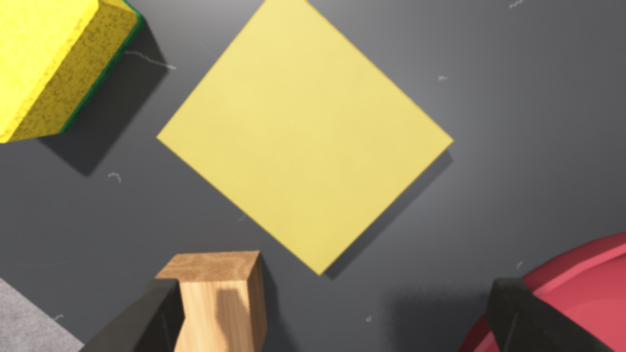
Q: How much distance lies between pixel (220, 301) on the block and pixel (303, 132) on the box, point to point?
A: about 79 millimetres
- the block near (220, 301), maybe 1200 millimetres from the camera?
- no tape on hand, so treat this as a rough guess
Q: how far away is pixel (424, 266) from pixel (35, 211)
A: about 192 millimetres
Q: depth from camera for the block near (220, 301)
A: about 166 millimetres
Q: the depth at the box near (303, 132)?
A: about 158 millimetres
